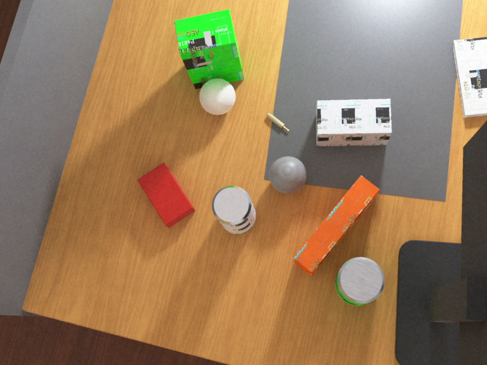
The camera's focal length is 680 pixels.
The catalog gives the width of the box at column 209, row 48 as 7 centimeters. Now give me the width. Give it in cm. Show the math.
Physical size ≈ 7.0 cm (your figure)
There's nothing to calculate: the width is 7.0 cm.
